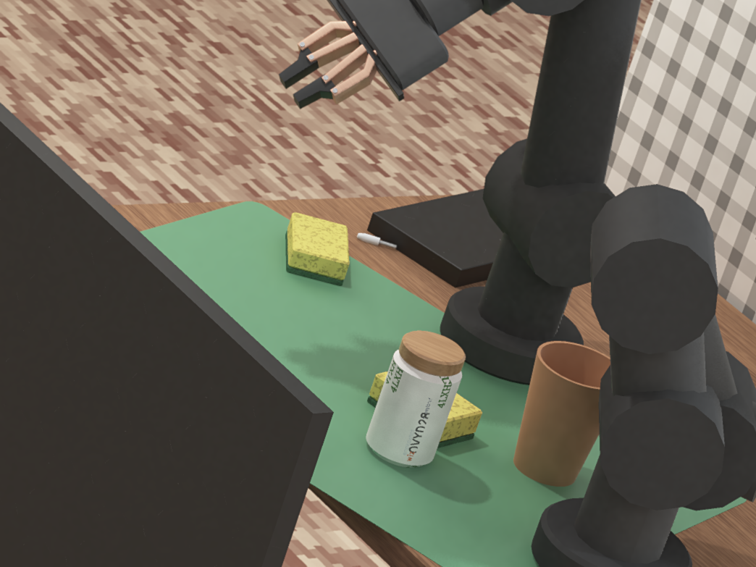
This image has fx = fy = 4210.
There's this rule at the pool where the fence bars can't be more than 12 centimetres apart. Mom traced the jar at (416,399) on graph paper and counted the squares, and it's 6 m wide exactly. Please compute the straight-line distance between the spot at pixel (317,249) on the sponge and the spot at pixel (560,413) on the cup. 39 centimetres
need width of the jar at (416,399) 6 m can't be right. It looks like about 6 centimetres.
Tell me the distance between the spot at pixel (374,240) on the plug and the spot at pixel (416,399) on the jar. 47 centimetres
